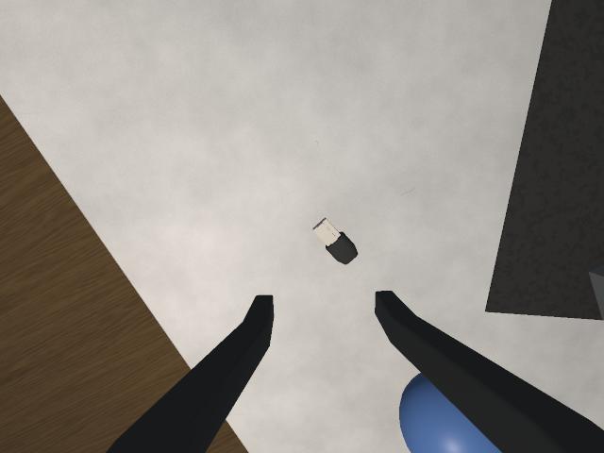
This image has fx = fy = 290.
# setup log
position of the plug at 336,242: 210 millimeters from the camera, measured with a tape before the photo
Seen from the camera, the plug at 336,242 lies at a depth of 210 millimeters.
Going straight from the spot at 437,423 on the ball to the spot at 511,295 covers 118 millimeters.
